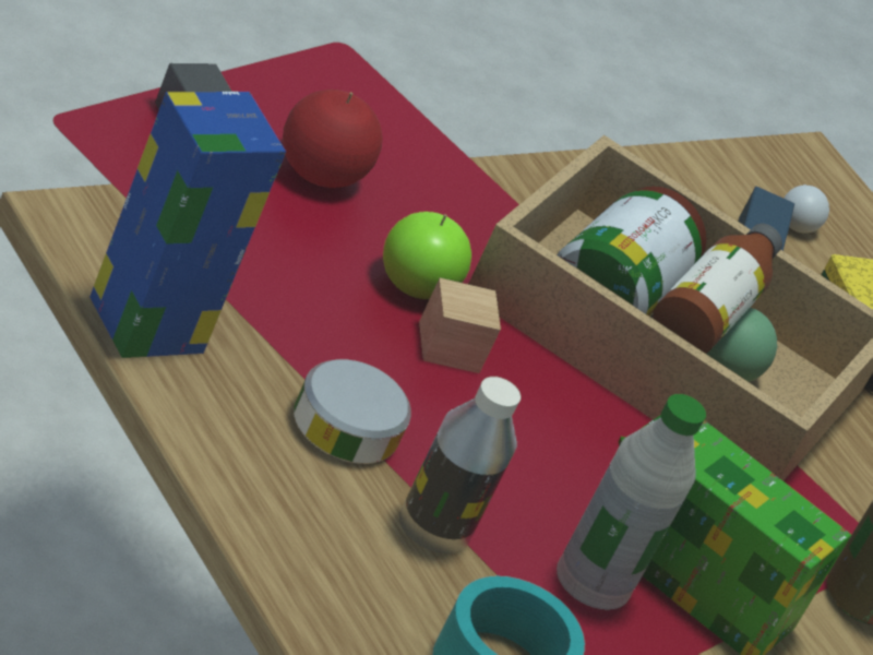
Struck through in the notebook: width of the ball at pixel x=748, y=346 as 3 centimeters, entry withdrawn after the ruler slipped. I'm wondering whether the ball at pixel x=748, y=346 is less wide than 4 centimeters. nope
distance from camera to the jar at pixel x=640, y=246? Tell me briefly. Its depth is about 253 centimeters.
